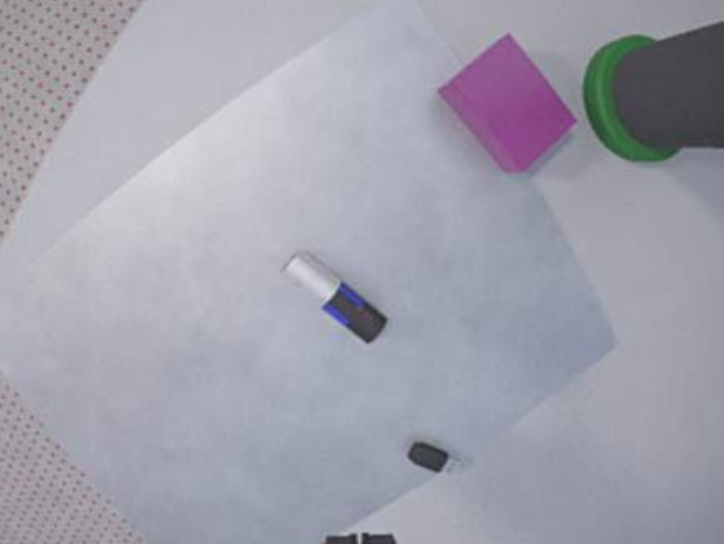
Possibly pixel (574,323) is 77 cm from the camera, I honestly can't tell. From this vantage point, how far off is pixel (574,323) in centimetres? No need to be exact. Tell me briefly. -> Somewhere near 36 cm.
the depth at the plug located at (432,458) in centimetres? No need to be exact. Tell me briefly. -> Looks like 36 cm.
